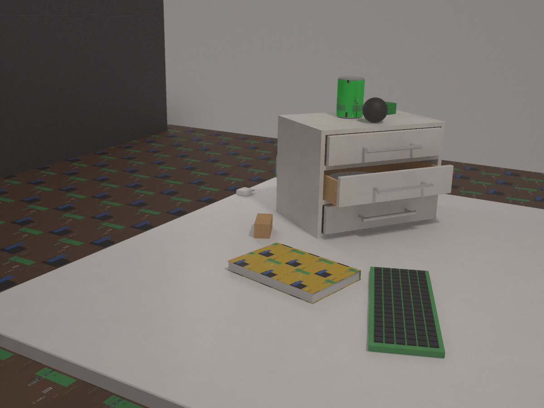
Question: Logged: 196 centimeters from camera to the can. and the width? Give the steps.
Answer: Depth ≈ 196.0 cm (as stated)
Edge pixels: (336, 96), (364, 98)
Size in pixels = √((364 - 336)² + (98 - 96)²) = 28 px
Focal length ≈ 630 px
Actual size = depth × size in pixels / focal length = 196.0 × 28 / 630 = 8.7 cm
